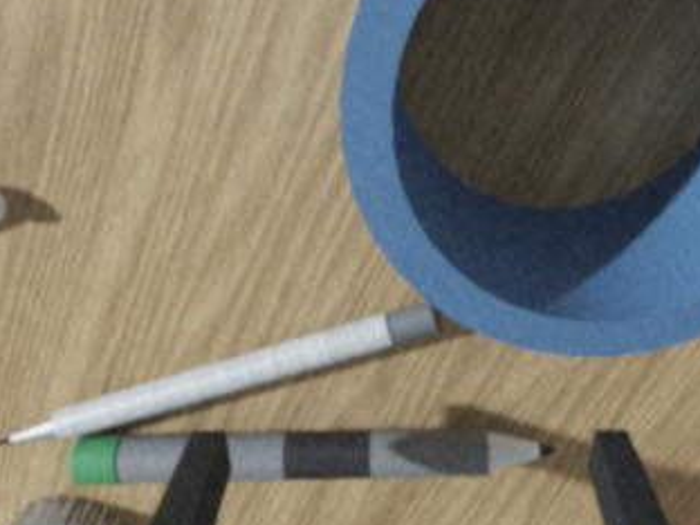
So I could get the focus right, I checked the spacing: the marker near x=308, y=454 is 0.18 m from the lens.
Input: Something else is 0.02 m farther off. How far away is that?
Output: 0.2 m
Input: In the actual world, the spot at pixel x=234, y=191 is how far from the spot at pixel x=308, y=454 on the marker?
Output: 0.07 m
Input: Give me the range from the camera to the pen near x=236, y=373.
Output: 0.17 m
